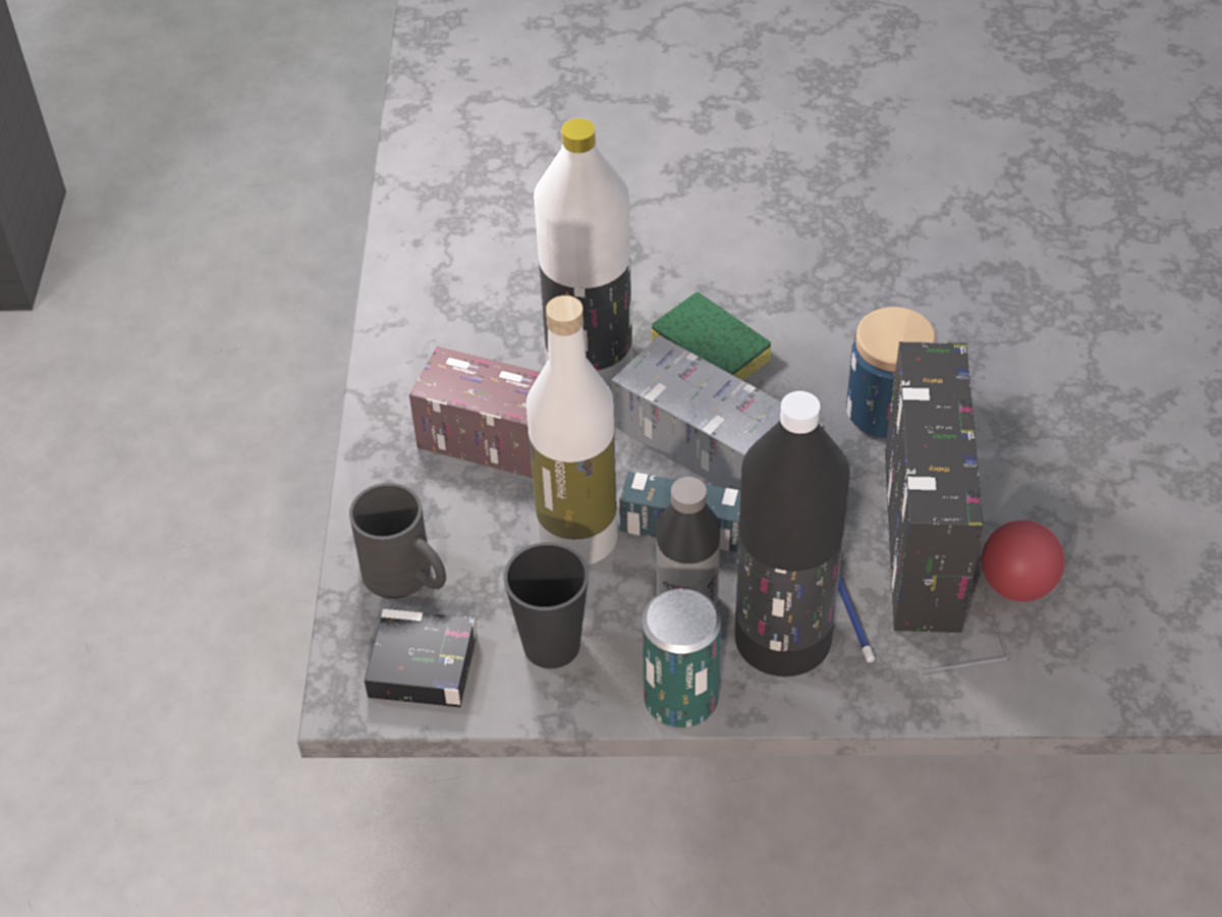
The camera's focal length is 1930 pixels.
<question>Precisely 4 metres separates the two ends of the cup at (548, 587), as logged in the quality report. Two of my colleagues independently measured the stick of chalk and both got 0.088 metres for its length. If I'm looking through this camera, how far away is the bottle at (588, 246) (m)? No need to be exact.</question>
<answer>Roughly 1.8 metres</answer>
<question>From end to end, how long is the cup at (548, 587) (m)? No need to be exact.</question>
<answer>Roughly 0.1 metres. The 4 metres figure must have the wrong number or unit.</answer>
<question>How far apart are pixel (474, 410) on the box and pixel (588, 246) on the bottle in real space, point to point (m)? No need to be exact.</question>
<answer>Roughly 0.2 metres</answer>
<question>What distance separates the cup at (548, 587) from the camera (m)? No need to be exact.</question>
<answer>Roughly 1.7 metres</answer>
